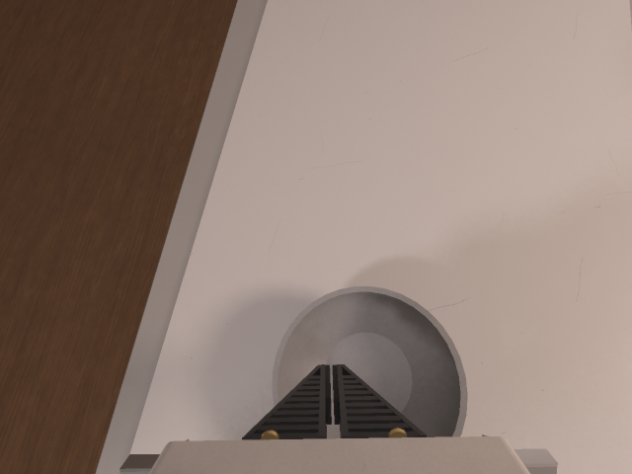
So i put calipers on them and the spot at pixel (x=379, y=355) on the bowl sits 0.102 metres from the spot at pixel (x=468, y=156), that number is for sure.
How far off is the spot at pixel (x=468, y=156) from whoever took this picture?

Depth: 0.165 metres.

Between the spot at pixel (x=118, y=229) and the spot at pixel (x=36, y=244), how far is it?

I get 0.237 metres.

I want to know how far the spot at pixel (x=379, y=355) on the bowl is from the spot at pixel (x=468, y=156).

No need to estimate: it's 0.102 metres.

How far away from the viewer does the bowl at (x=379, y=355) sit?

The camera is 0.142 metres from the bowl at (x=379, y=355).

